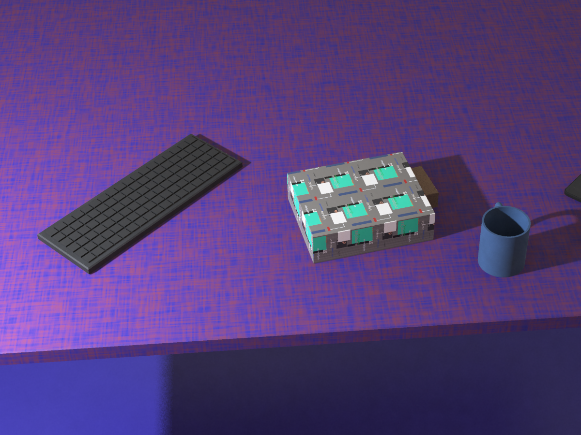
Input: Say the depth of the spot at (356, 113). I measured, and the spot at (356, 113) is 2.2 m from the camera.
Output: 2.2 m
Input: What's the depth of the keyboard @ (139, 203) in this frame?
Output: about 2 m
